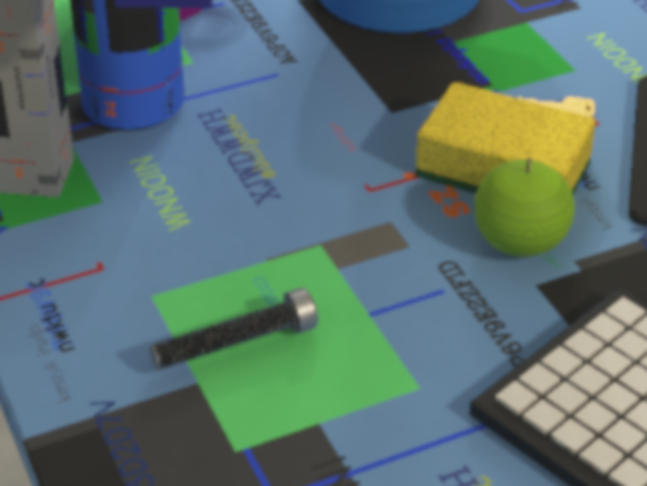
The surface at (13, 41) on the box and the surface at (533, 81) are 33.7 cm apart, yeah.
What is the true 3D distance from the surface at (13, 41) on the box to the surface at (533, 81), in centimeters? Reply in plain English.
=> The surface at (13, 41) on the box and the surface at (533, 81) are 33.7 cm apart.
